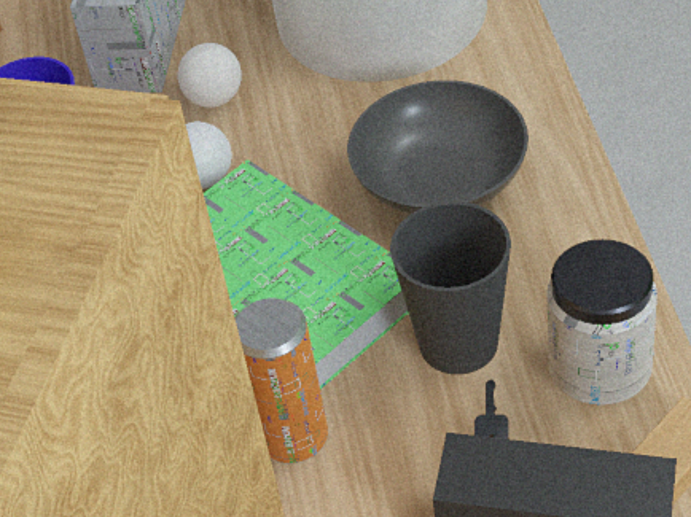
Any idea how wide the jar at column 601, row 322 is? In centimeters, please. 7.1
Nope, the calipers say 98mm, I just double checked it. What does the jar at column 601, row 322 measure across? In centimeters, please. 9.8
